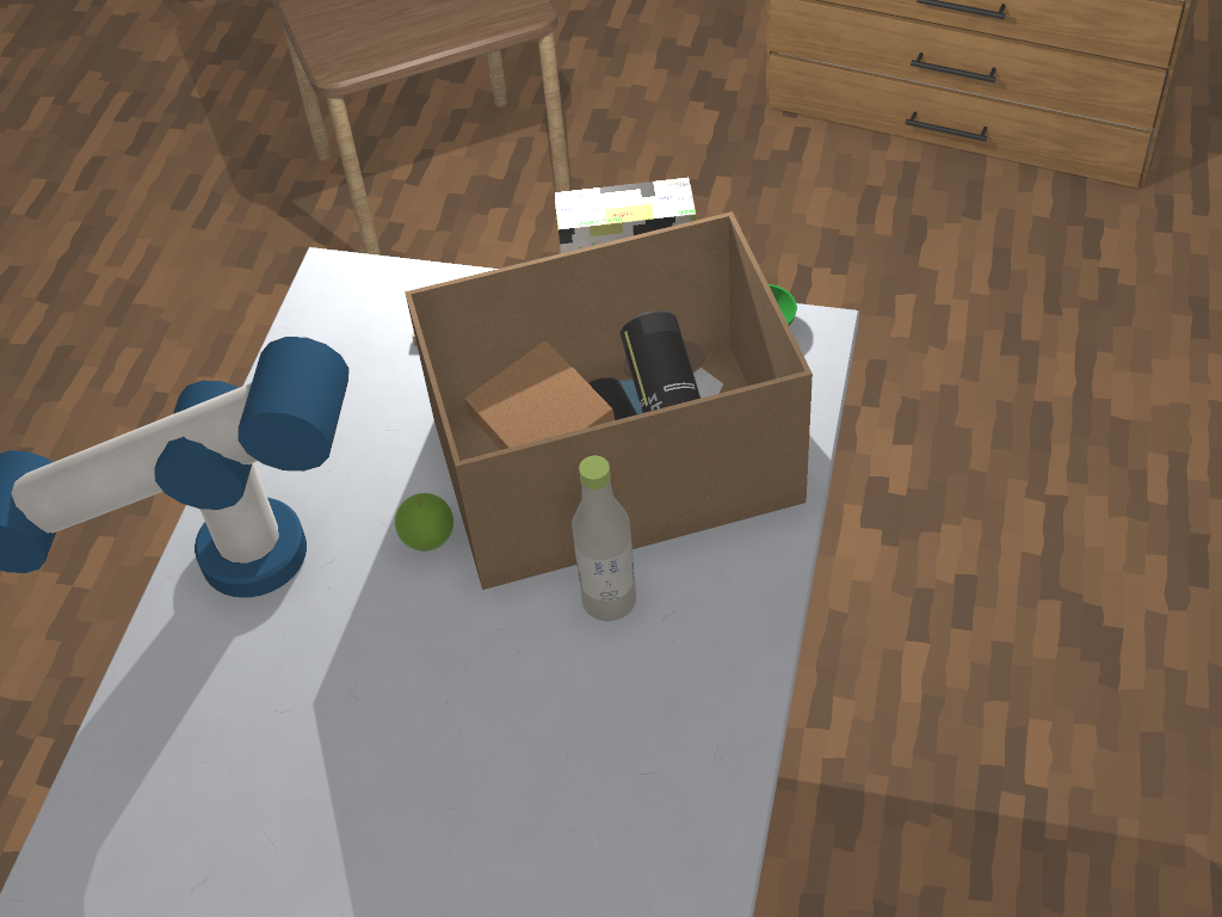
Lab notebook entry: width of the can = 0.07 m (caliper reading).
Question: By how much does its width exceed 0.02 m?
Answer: 0.05 m

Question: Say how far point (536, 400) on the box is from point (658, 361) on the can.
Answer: 0.15 m

